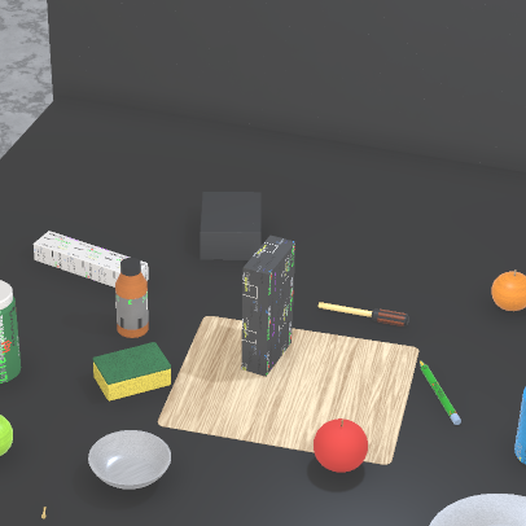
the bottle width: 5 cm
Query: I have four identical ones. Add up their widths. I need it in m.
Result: 0.2 meters
